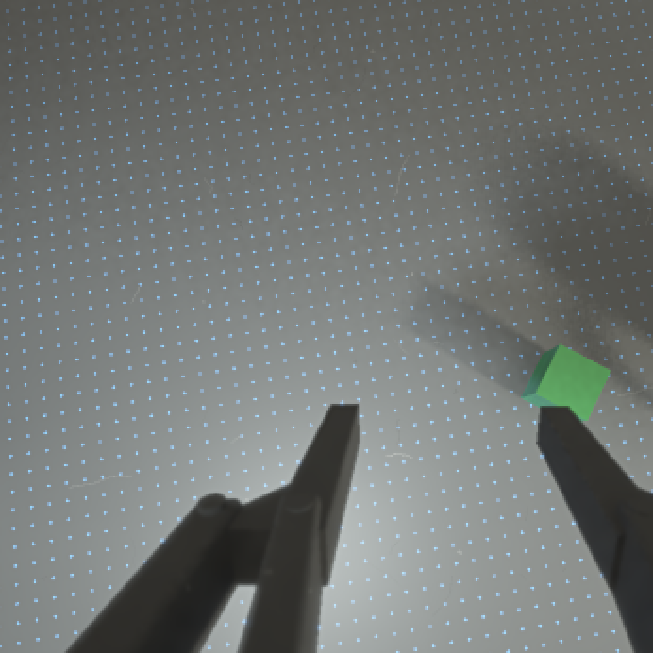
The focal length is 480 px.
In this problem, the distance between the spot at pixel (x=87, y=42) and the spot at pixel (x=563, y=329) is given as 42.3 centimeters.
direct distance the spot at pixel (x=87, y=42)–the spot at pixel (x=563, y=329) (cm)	42.3
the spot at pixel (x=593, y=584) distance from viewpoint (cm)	27.8
